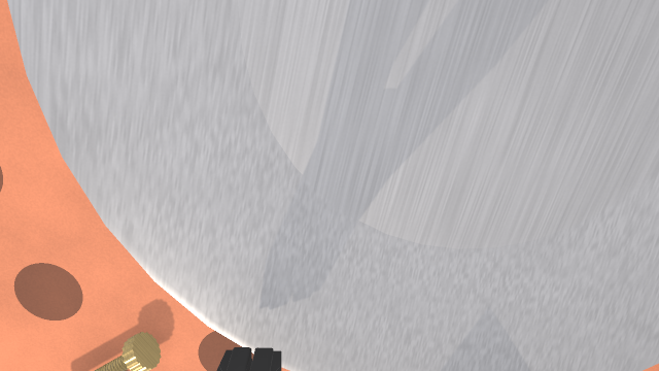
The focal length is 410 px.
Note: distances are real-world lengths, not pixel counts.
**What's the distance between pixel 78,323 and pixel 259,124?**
11 centimeters

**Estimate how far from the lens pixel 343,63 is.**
13 centimeters

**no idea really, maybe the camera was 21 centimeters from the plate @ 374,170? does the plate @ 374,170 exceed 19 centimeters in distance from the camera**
No

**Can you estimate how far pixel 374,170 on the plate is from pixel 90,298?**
12 centimeters

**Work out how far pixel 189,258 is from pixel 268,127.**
5 centimeters

